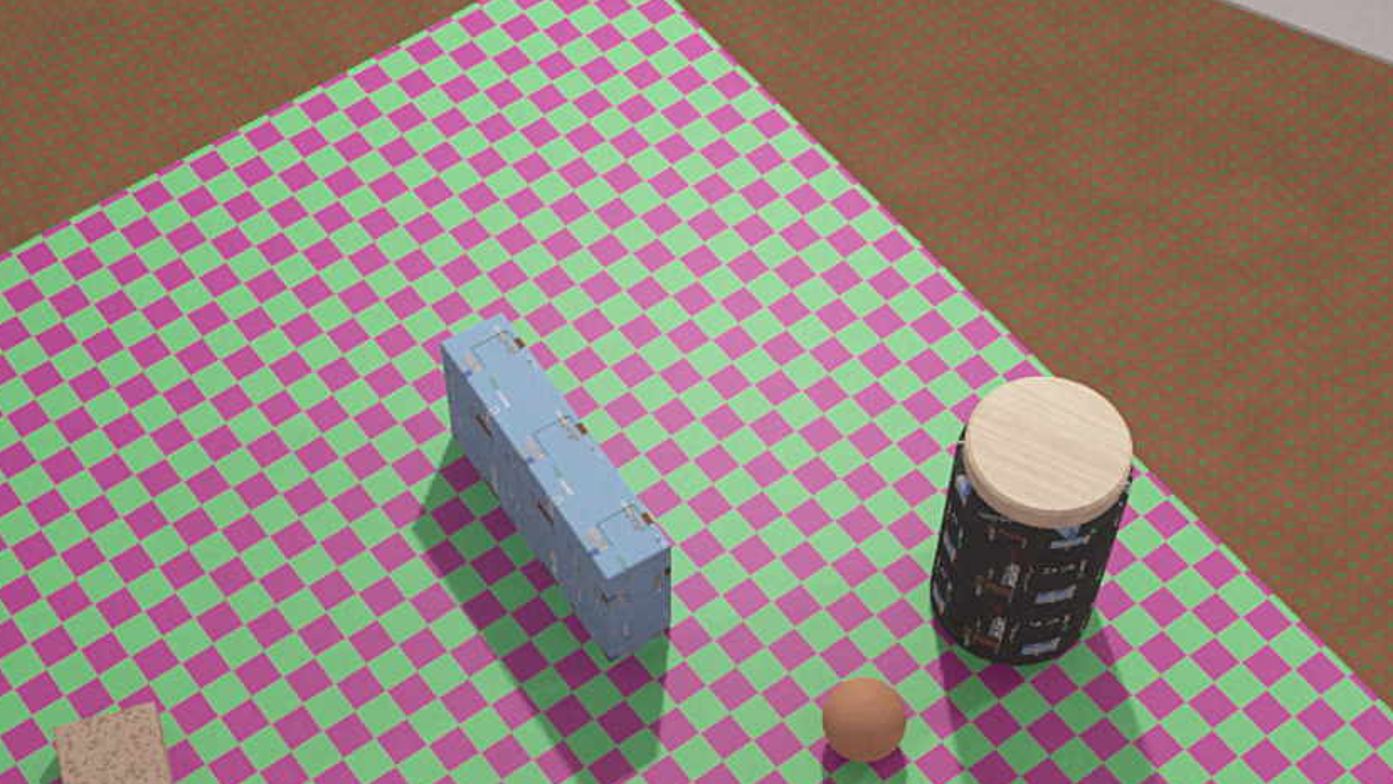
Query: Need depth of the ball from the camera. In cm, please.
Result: 118.1 centimeters
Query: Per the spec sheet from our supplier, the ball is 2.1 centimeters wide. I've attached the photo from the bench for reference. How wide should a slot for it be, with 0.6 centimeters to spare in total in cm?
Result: 2.7 centimeters
